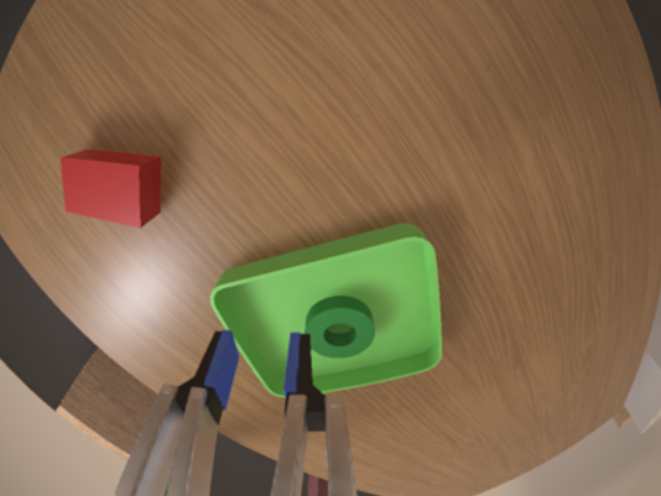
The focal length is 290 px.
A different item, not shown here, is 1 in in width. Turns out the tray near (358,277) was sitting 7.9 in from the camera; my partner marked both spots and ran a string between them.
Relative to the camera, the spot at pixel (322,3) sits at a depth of 4.8 in.
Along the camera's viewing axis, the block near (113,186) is 5.5 in out.
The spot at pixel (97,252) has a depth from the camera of 7.5 in.
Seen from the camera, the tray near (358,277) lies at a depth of 7.9 in.
